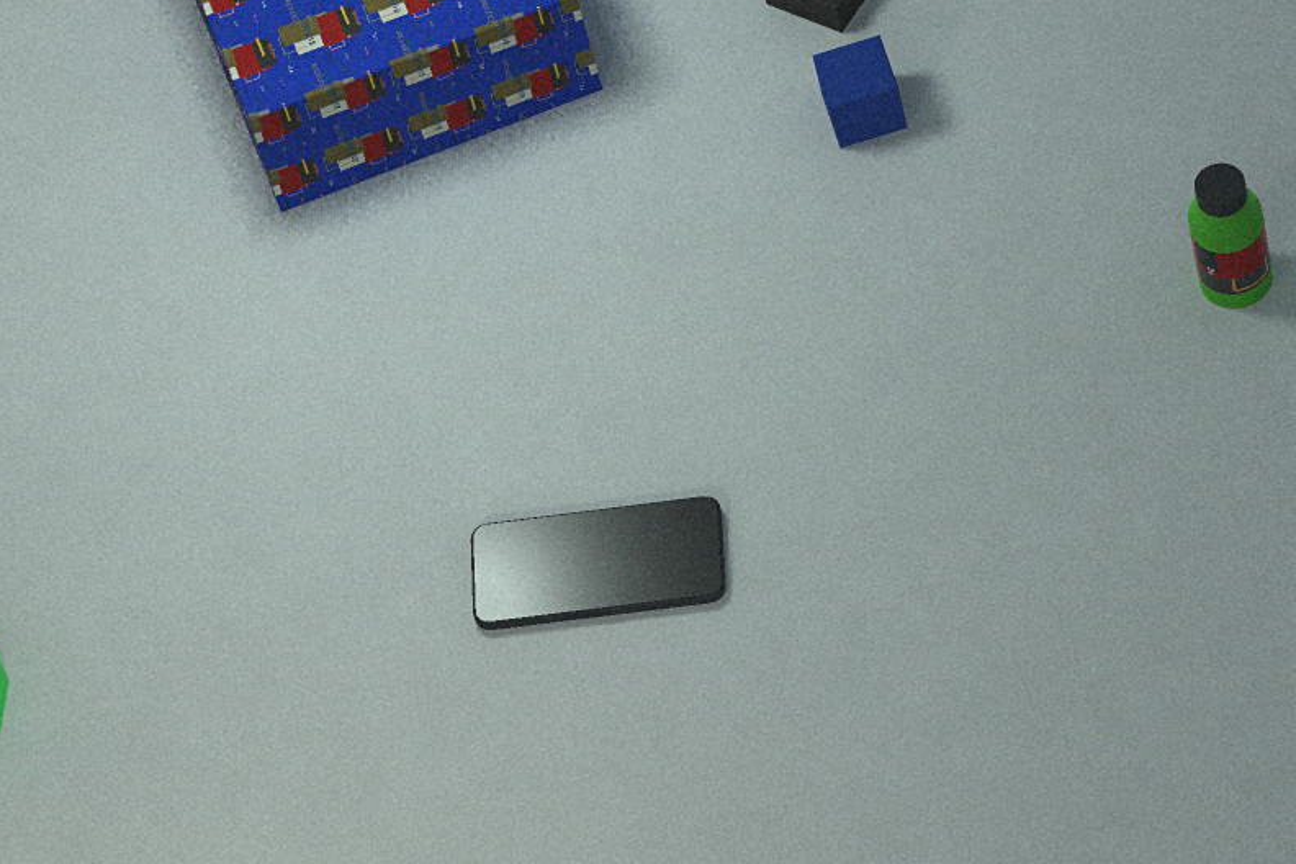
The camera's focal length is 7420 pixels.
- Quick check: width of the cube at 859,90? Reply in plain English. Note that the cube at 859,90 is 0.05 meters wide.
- I'll go with the given 0.05 meters.
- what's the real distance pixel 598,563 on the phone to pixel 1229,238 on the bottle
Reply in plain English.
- It comes to 0.47 meters.
